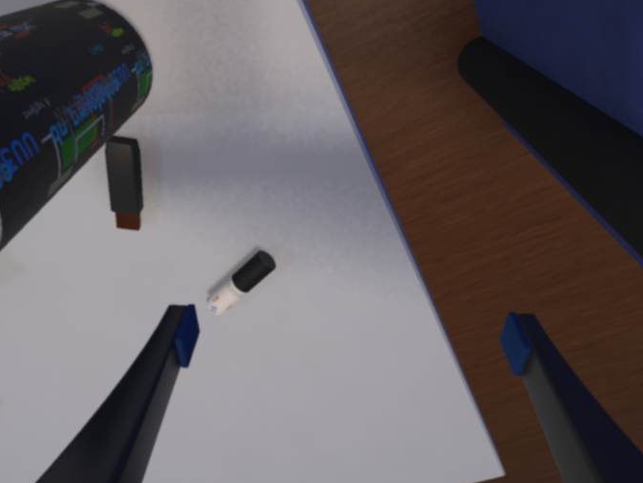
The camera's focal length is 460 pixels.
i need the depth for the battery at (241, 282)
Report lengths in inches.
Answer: 10.7 in
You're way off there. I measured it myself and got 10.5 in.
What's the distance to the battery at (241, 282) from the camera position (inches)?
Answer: 10.5 in
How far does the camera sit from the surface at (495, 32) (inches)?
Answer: 29.4 in
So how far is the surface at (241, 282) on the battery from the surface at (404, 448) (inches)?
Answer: 9.1 in
